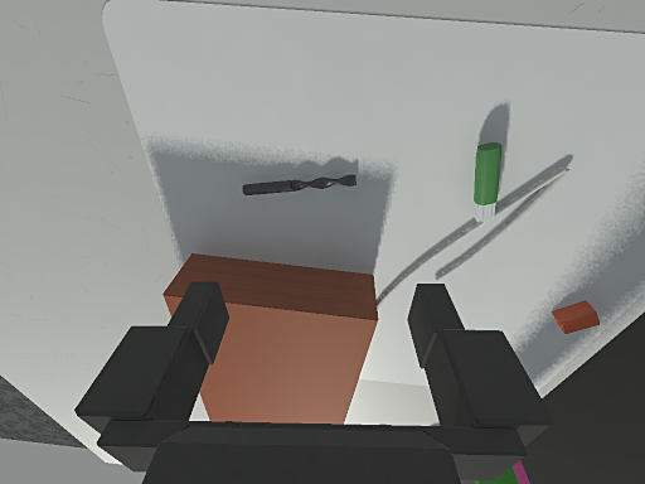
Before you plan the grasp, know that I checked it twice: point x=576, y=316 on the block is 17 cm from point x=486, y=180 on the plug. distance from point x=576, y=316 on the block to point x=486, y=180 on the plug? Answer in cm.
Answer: 17 cm
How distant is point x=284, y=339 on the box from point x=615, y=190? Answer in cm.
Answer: 26.1 cm
